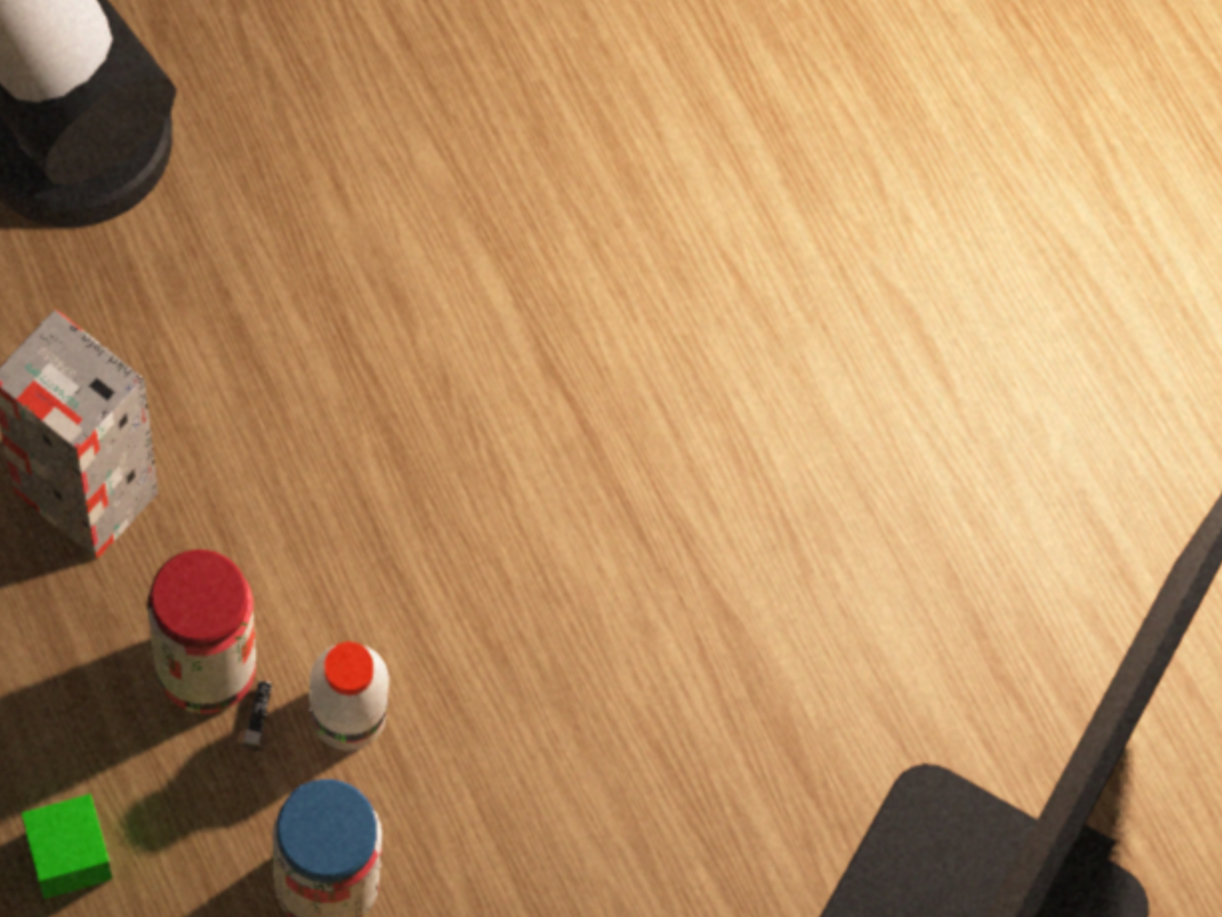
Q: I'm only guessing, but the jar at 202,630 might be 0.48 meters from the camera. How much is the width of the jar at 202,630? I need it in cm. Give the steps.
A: Depth ≈ 204.1 cm
Edges: (151, 634), (253, 628)
Size in pixels = √((253 − 151)² + (634 − 628)²) = 102 px
Focal length ≈ 3420 px
Physical size = depth × size in pixels / focal length = 204.1 × 102 / 3420 = 6.1 cm
